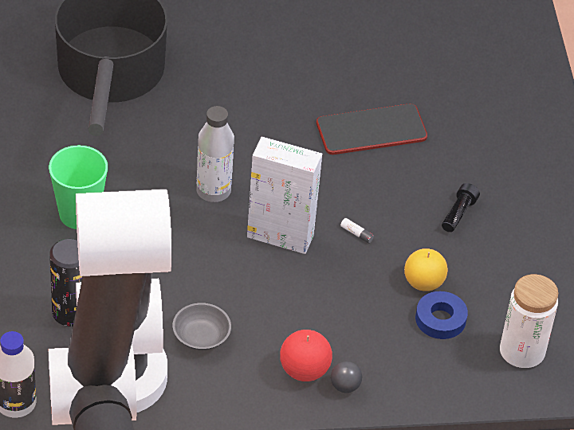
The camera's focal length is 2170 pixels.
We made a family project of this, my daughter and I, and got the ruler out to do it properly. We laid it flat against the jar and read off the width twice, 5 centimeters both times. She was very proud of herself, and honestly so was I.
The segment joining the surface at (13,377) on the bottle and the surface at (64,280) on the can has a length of 14 centimeters.
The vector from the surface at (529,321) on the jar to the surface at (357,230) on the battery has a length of 27 centimeters.
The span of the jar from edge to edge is 5 centimeters.
